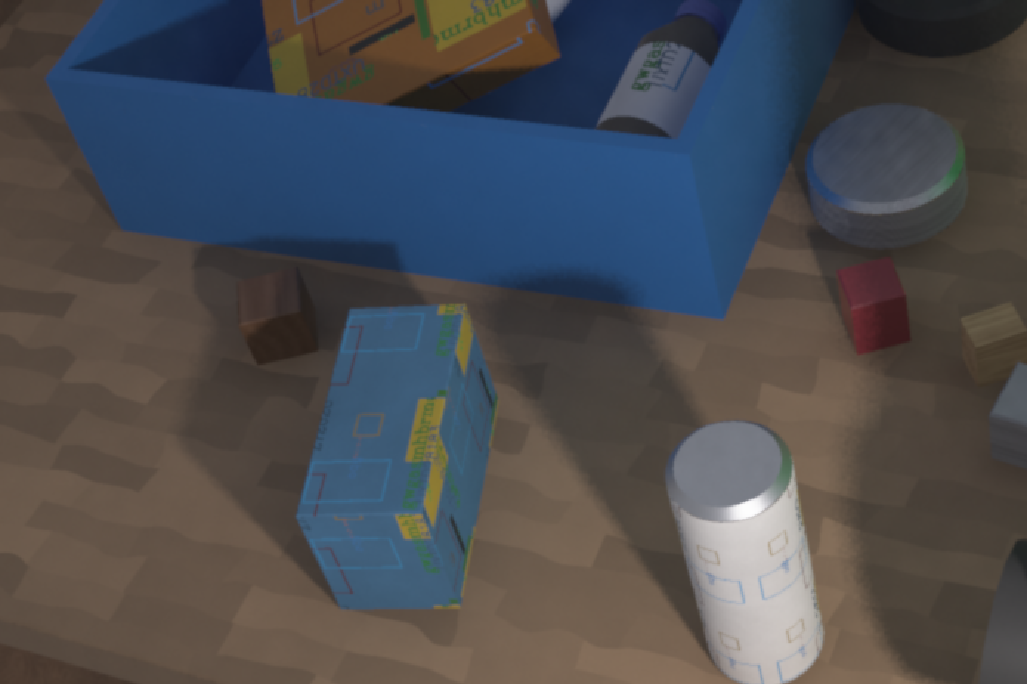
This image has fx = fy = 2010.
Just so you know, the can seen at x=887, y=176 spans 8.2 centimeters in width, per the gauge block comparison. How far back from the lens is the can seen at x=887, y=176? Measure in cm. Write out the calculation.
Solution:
Real size ~ 8.2 cm (from the question)
Opposite edges: (809, 185), (965, 168)
Size in the image = sqrt((965 - 809)**2 + (185 - 168)**2) = 157 px
Depth = focal length * real size / size in the image = 2010 * 8.2 / 157 = 105.0 cm
